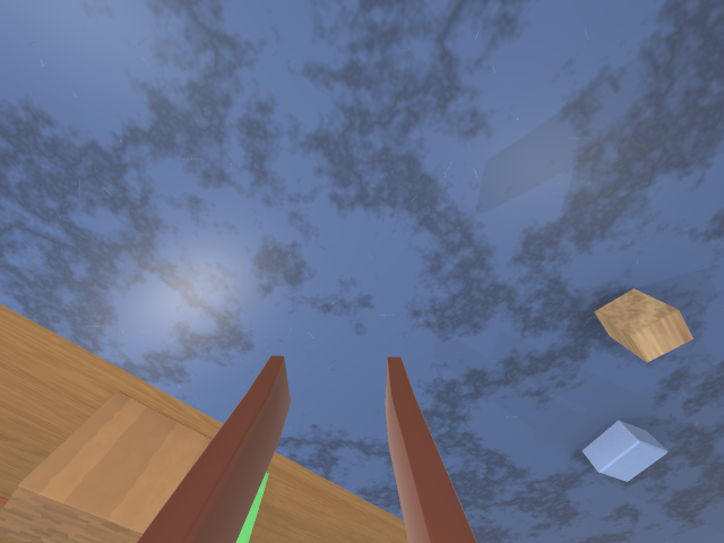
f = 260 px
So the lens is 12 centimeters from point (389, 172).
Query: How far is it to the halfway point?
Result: 6 centimeters
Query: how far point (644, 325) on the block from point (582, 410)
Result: 8.6 centimeters
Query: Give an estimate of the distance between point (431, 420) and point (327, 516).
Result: 146.8 centimeters
